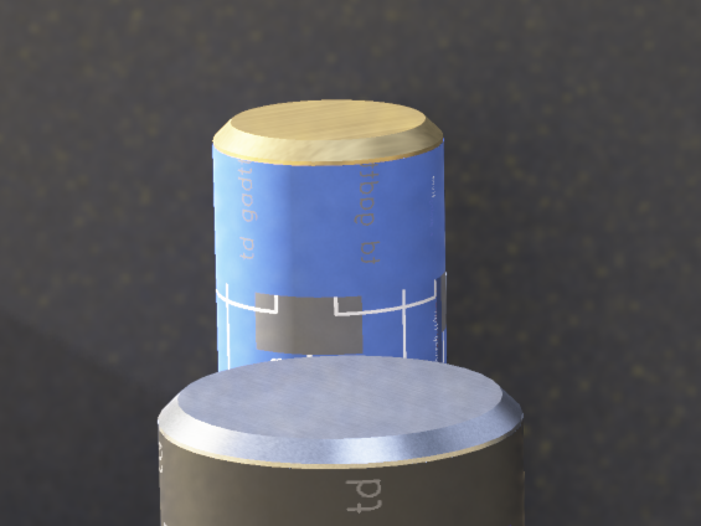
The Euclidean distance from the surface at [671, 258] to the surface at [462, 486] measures 215 mm.
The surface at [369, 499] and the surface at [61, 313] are 286 mm apart.
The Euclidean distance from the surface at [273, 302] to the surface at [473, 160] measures 81 mm.
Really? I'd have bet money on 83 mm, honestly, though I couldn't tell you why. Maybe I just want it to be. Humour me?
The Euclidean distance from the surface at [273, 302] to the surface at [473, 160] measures 81 mm.
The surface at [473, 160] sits 1287 mm from the camera.
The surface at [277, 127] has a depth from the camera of 1236 mm.
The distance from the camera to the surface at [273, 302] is 1229 mm.
